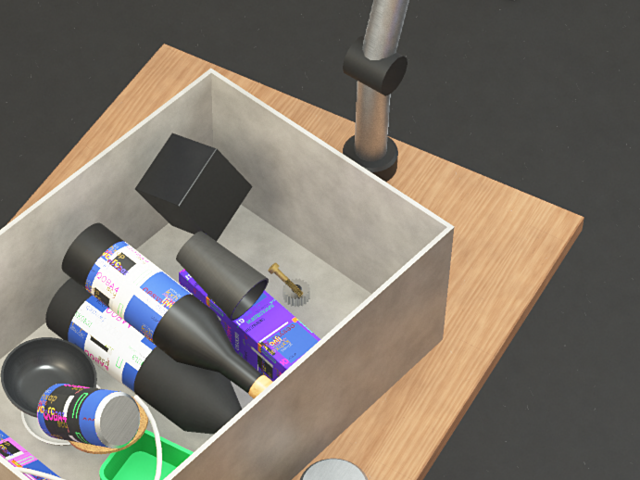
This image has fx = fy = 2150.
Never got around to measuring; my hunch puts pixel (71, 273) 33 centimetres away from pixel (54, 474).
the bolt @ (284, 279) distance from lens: 276 centimetres
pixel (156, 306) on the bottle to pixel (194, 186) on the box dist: 17 centimetres
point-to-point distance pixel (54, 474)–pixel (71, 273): 25 centimetres
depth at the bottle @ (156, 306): 257 centimetres
